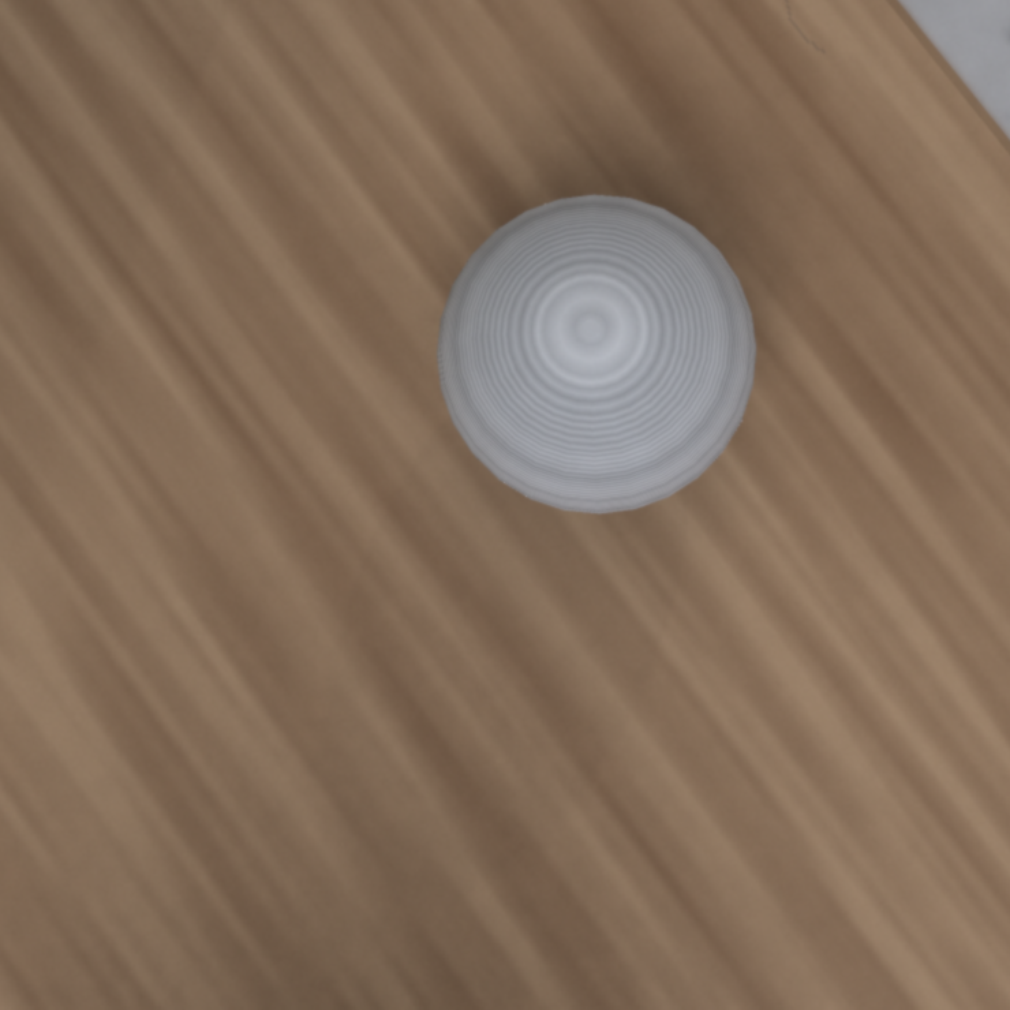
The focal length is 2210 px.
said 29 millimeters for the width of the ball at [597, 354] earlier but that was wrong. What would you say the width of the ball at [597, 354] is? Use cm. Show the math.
Distance ≈ 26.8 cm
Endpoints: (485, 241), (709, 465)
Size in pixels = √((709 - 485)² + (465 - 241)²) = 317 px
Actual size = distance · size in pixels / focal length = 26.8 · 317 / 2210 = 3.8 cm
